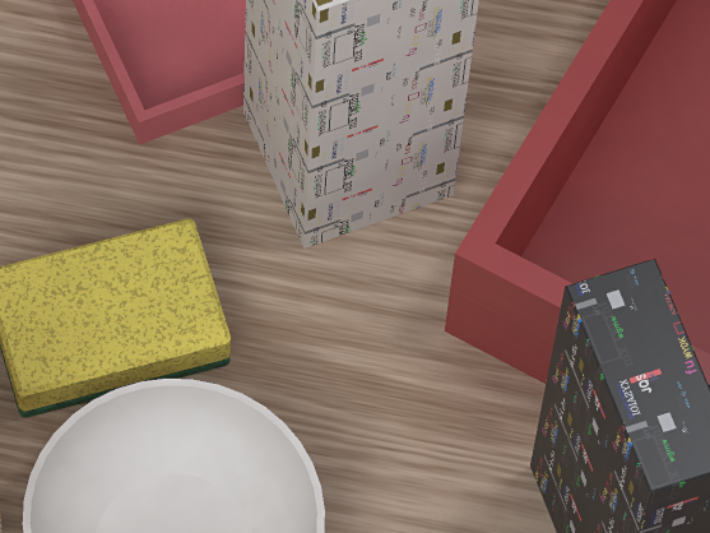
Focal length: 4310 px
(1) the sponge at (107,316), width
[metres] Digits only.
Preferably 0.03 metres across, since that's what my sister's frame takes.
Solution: 0.06
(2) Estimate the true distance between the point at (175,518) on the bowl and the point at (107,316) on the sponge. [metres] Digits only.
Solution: 0.09
